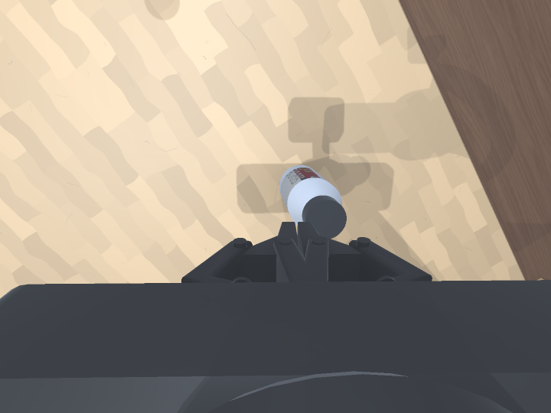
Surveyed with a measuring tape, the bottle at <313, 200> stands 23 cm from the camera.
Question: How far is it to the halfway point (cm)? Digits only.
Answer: 11.5

